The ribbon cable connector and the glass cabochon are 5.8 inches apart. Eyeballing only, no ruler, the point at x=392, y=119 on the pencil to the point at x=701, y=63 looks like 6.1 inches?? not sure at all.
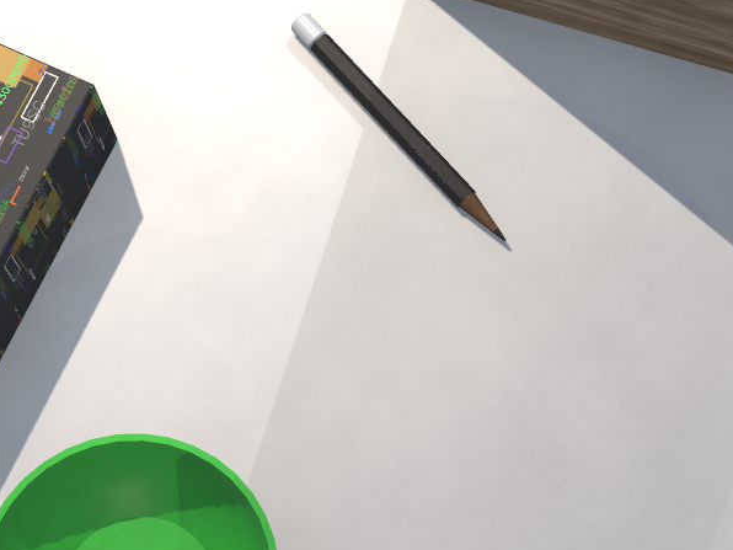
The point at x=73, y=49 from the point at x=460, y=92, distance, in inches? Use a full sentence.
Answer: Measured in 3D, the distance from the point at x=73, y=49 to the point at x=460, y=92 is 6.9 inches.
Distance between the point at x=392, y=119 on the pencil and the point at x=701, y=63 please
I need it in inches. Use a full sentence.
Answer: The segment joining the point at x=392, y=119 on the pencil and the point at x=701, y=63 has a length of 5.6 inches.
